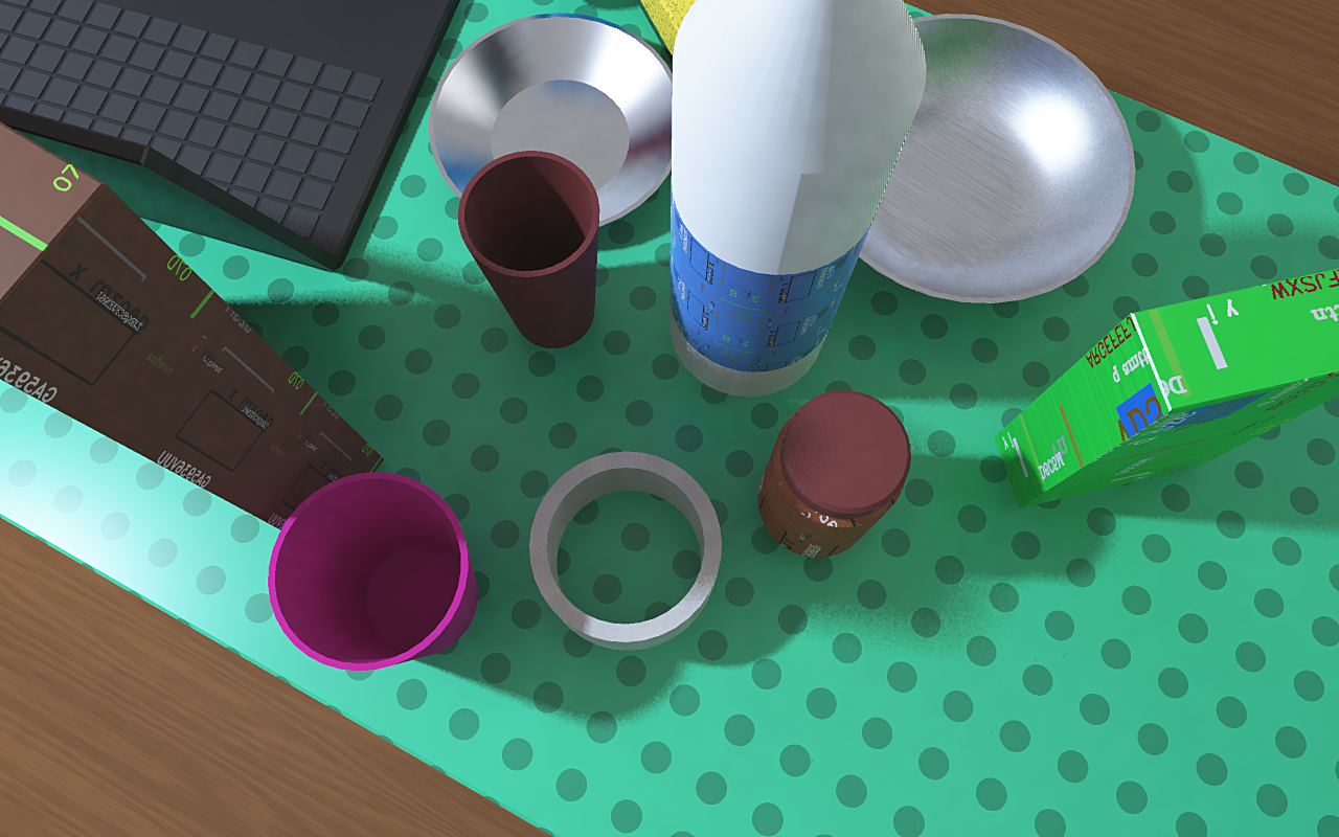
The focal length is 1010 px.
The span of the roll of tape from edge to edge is 0.09 meters.
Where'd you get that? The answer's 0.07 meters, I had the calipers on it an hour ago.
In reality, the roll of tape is 0.07 meters wide.
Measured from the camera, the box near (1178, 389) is 0.28 meters away.
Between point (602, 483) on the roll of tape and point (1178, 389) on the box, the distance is 0.2 meters.
